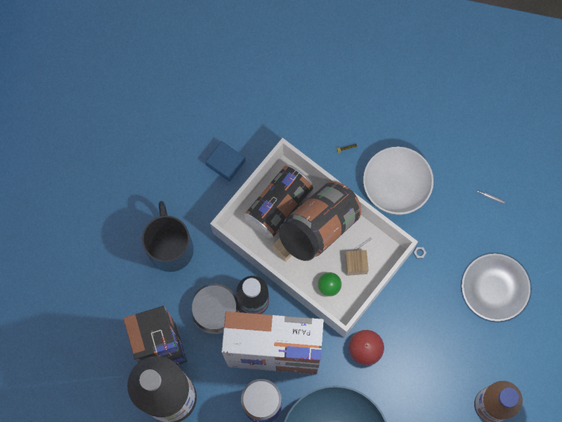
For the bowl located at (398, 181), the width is 0.12 m.
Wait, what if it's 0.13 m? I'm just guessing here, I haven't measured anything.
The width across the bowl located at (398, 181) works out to 0.12 m.
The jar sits 1.86 m from the camera.
